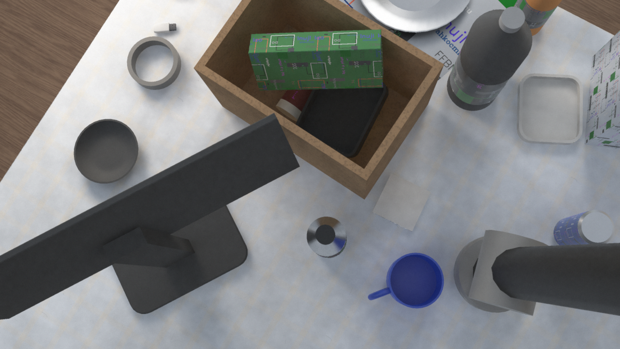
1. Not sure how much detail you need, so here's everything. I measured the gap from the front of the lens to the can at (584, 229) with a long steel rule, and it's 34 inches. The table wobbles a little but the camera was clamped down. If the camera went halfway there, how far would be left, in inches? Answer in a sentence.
It works out to 17 inches.
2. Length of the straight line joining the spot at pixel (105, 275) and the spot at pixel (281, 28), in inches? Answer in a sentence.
I get 18 inches.
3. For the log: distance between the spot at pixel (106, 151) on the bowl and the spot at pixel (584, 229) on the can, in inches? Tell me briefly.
27 inches
